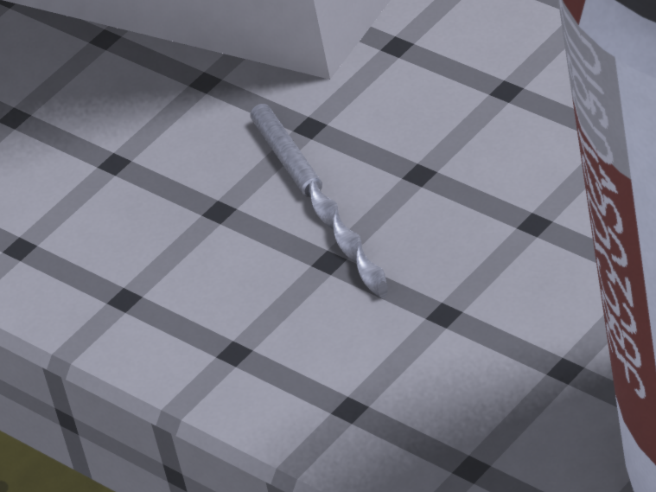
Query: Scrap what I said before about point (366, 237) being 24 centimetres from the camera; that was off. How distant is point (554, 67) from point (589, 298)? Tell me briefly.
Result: The distance from point (589, 298) to point (554, 67) is 6.1 centimetres.
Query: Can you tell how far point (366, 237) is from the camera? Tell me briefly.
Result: The camera sees point (366, 237) at a depth of 58.4 centimetres.
